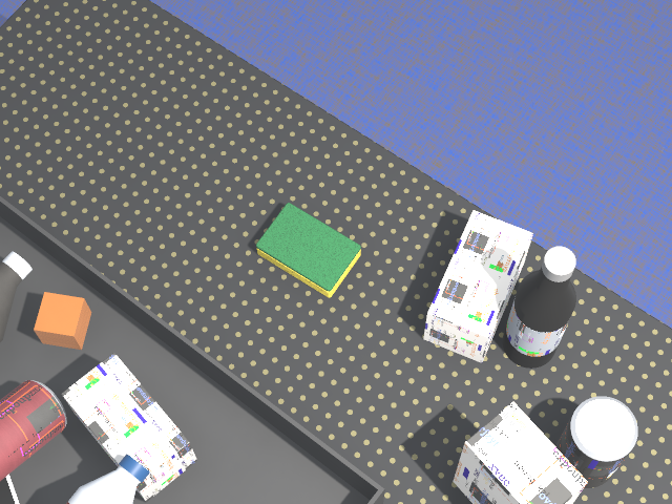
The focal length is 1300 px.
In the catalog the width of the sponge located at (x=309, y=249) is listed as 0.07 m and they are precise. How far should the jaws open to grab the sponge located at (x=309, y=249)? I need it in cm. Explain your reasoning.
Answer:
Physical size ~ 7.0 cm, as given
So the width is 7.0 cm.
